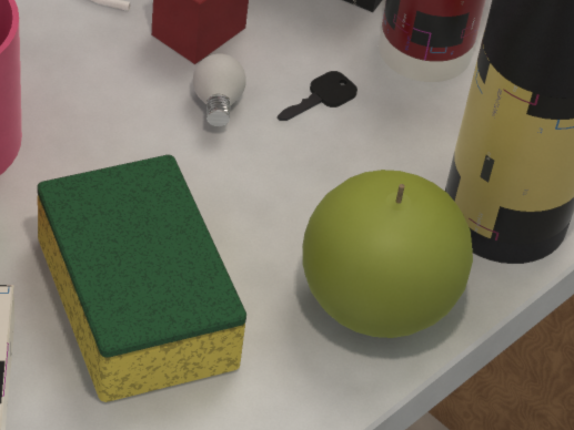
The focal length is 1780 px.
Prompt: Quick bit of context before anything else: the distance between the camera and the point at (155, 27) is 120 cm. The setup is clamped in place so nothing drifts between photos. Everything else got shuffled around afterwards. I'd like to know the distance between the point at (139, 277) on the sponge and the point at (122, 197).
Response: about 6.1 cm

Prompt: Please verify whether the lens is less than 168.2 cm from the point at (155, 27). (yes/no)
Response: yes

